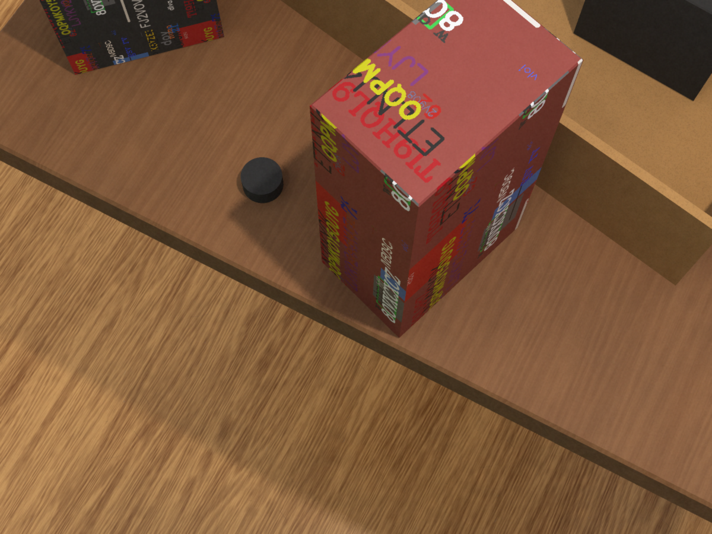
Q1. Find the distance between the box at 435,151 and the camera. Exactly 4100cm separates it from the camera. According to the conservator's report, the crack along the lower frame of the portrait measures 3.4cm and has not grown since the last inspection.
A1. That 4100cm doesn't fit this picture. I'd estimate 40.4cm.

